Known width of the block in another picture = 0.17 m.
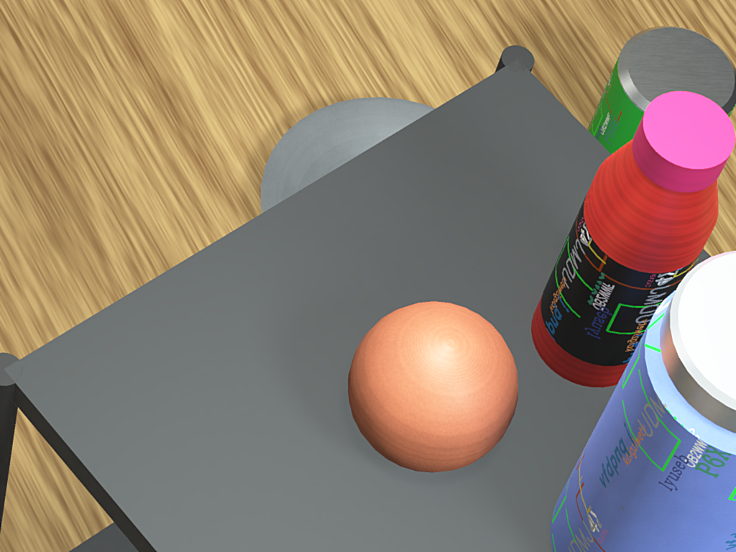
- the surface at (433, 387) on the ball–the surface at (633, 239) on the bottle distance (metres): 0.08
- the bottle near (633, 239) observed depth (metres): 0.84
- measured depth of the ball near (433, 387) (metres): 0.84
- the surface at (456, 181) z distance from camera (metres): 0.95
